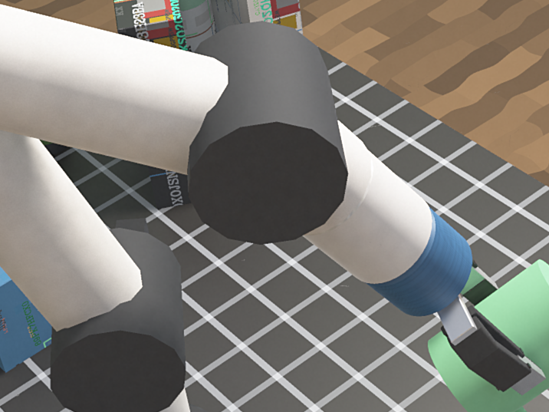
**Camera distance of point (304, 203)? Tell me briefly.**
In camera coordinates, point (304, 203) has a depth of 867 mm.

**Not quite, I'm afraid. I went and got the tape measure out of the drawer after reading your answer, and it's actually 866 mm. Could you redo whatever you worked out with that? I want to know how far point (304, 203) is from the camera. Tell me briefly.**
Measured from the camera, point (304, 203) is 866 mm away.

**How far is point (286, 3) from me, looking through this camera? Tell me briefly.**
Relative to the camera, point (286, 3) sits at a depth of 1363 mm.

